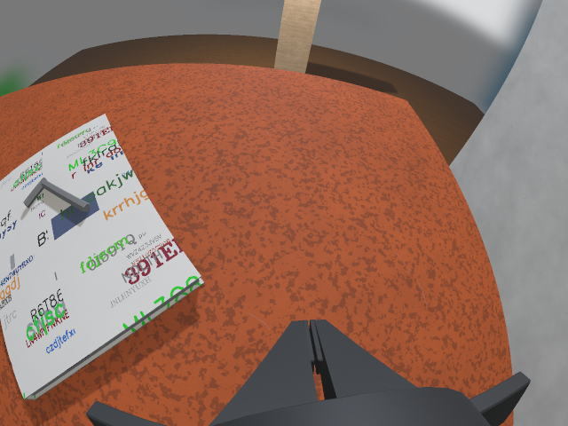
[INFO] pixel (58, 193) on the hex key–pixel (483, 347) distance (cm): 30.5
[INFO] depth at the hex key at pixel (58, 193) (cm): 11
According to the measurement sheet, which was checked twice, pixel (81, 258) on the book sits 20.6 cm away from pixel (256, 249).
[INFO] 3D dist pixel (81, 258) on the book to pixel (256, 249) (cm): 20.6
